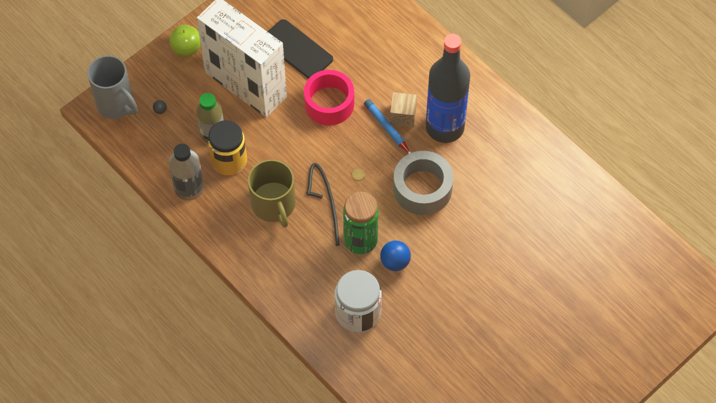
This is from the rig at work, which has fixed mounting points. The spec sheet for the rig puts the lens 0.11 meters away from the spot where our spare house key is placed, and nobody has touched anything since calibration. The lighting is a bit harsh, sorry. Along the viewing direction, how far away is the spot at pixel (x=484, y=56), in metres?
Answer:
4.24 meters
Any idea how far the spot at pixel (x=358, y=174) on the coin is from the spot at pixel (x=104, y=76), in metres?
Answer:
0.53 meters
